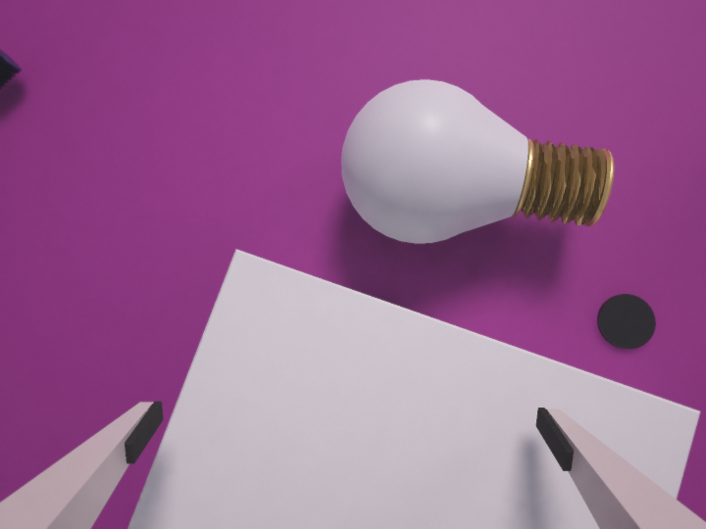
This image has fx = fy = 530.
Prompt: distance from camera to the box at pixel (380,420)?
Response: 16.5 centimetres

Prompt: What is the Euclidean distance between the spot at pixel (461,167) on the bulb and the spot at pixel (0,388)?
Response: 19.1 centimetres

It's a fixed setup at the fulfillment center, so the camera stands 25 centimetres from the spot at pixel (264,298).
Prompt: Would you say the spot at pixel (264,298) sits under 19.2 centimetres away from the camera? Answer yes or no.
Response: no

